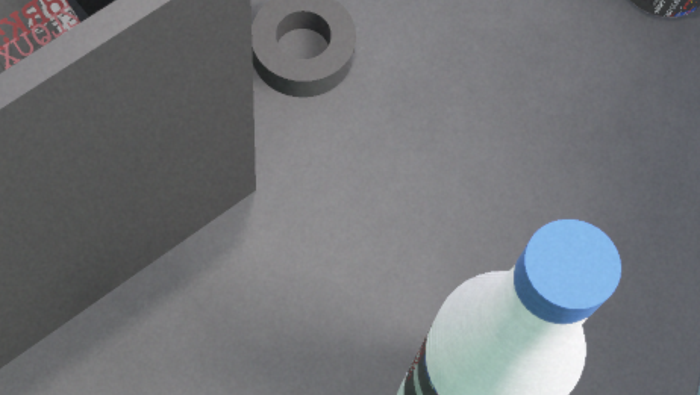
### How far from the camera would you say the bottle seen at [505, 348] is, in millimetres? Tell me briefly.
384 mm or so.

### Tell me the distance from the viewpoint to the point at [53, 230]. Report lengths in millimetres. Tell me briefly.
Roughly 459 mm.

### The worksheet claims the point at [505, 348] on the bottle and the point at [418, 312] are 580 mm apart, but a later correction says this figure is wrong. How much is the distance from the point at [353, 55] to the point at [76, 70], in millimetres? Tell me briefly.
Somewhere around 274 mm.

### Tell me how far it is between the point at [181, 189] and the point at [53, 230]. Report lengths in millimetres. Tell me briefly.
About 80 mm apart.

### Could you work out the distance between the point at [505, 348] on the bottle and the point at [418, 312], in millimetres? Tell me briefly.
Just about 188 mm.

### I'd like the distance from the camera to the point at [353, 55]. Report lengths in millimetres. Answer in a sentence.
The camera is 625 mm from the point at [353, 55].

